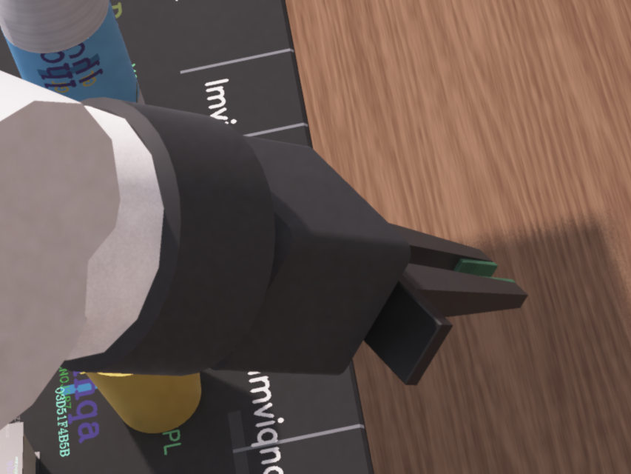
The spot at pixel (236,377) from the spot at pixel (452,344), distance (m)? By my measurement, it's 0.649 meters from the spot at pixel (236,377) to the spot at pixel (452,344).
0.649 meters
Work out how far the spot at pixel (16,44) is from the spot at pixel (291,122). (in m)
0.15 meters
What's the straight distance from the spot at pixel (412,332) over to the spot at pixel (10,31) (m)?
0.431 meters
